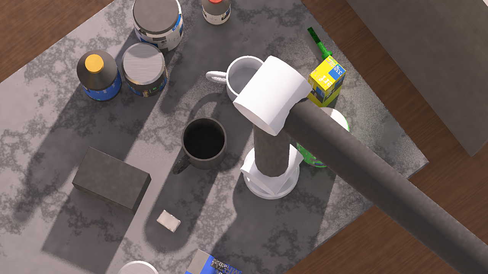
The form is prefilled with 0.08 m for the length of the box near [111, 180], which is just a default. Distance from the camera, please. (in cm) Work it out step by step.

Real span ~ 12.0 cm
Endpoints: (79, 166), (143, 195)
Span in pixels = sqrt((143 - 79)**2 + (195 - 166)**2) = 70 px
Focal length ~ 1550 px
Depth = focal length * real span / span in pixels = 1550 * 12.0 / 70 = 265.7 cm
